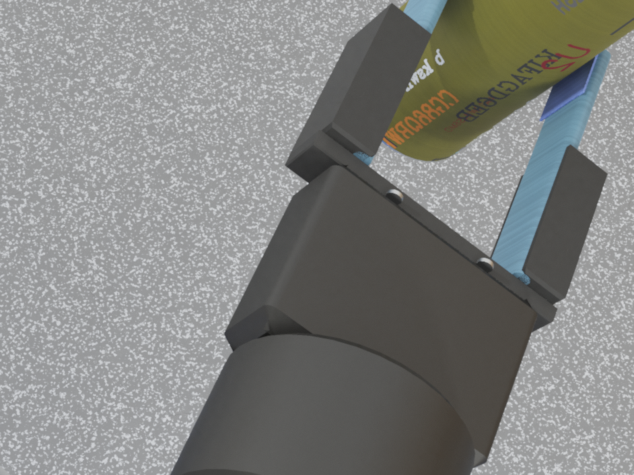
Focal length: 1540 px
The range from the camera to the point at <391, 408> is 15 inches.
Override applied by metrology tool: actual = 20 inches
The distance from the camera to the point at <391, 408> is 20 inches.
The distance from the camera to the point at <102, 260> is 91 inches.
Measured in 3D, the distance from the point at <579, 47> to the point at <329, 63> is 77 inches.
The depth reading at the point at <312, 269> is 22 inches.
